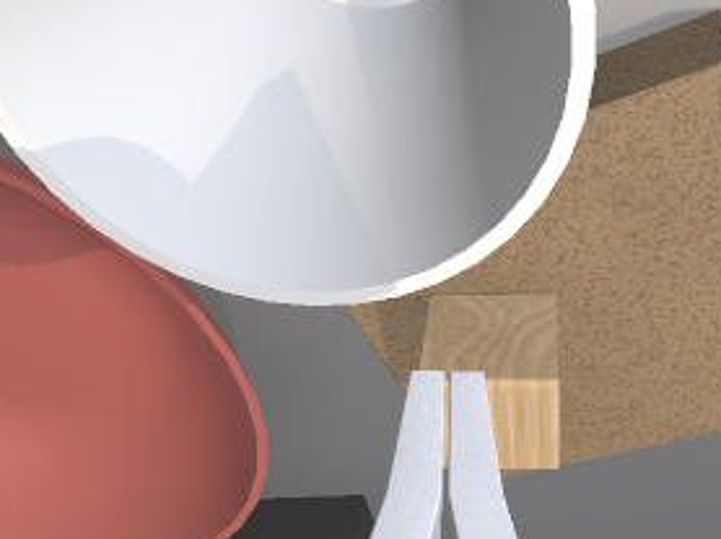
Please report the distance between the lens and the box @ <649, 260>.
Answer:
204 millimetres
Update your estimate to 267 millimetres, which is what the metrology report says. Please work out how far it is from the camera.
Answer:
267 millimetres
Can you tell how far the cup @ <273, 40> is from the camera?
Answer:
241 millimetres
